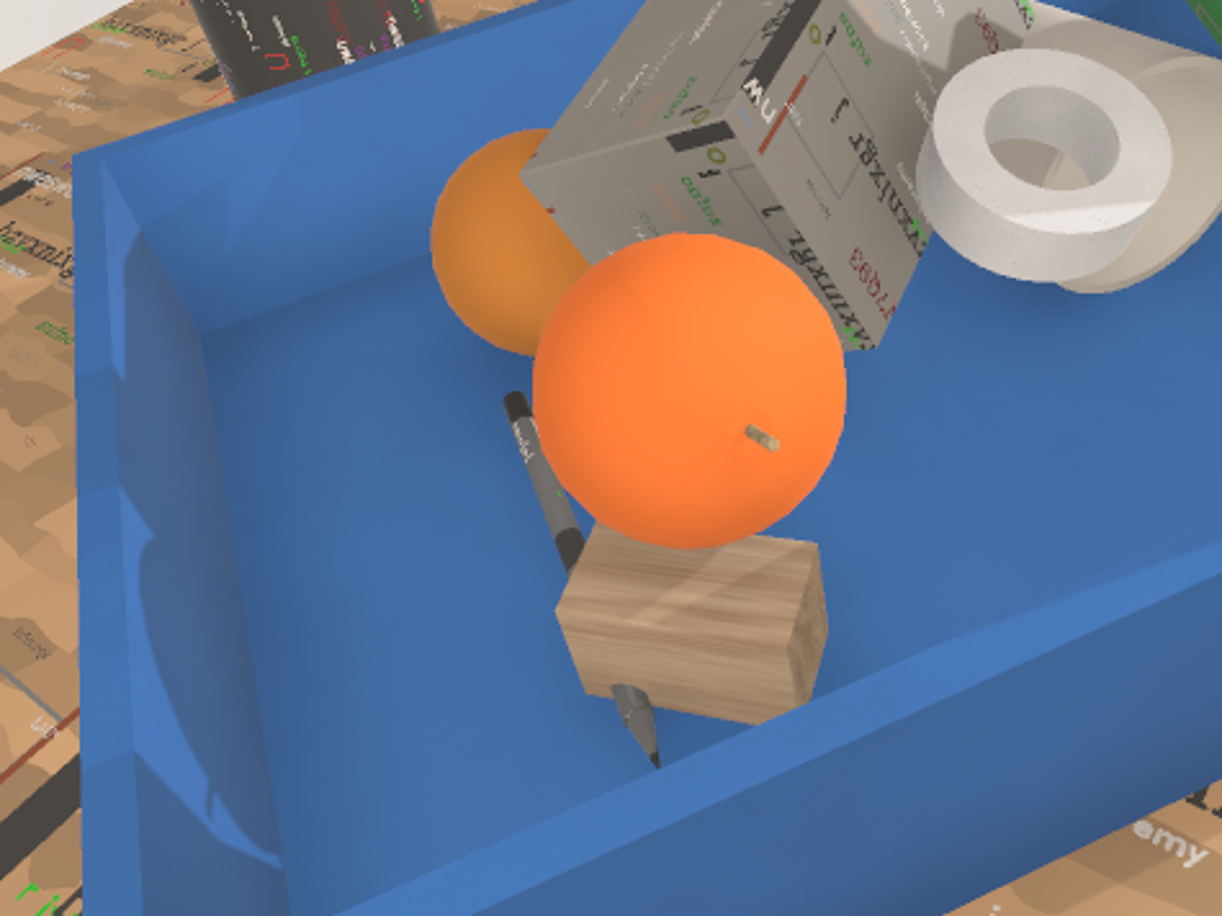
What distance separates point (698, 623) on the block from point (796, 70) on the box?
12.4 centimetres
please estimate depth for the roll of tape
29.6 centimetres
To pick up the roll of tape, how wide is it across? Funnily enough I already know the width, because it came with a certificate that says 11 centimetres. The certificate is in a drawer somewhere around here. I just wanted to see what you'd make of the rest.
11 centimetres
